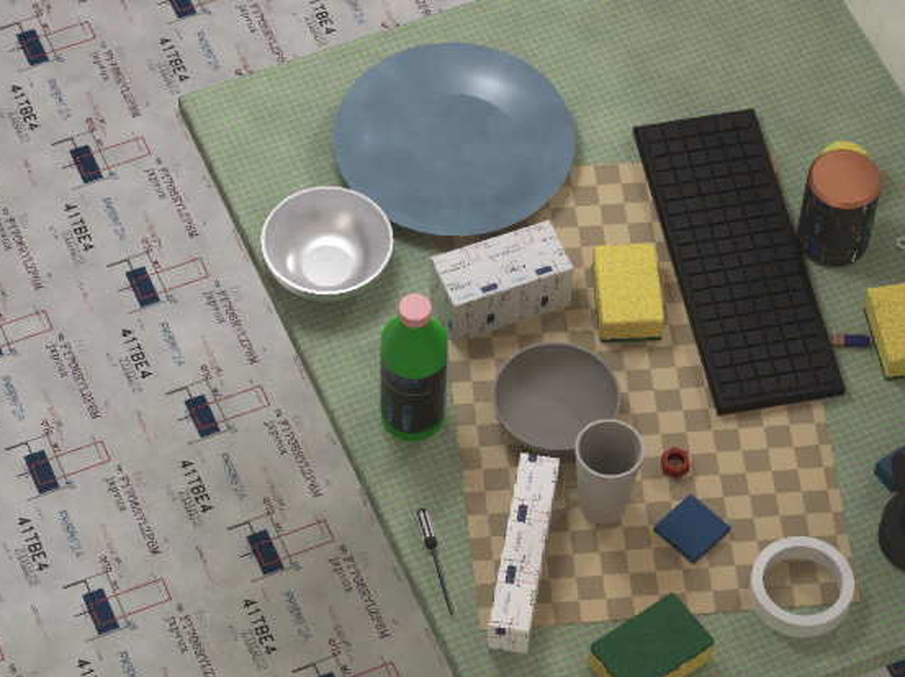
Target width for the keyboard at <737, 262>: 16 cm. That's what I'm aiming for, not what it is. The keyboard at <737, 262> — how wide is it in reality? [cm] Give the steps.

Distance ≈ 322.8 cm
Endpoints: (678, 279), (797, 243)
Span in pixels = √((797 − 678)² + (279 − 243)²) = 124 px
Focal length ≈ 3180 px
Physical span = distance × span in pixels ÷ focal length = 322.8 × 124 ÷ 3180 = 12.6 cm
